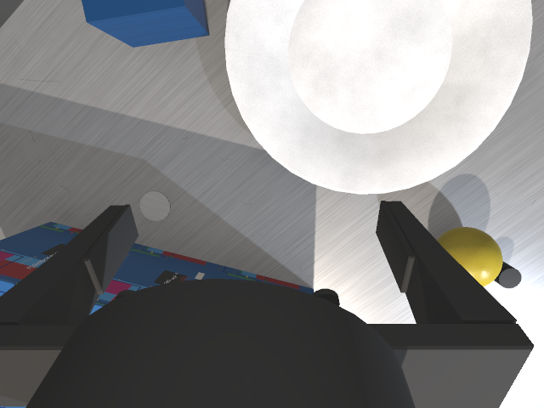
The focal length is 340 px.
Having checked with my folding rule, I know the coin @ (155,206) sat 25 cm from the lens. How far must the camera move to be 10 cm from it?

15 cm

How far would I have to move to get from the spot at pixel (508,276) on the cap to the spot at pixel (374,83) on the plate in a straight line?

16 cm

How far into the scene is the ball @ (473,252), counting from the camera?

20.7 cm

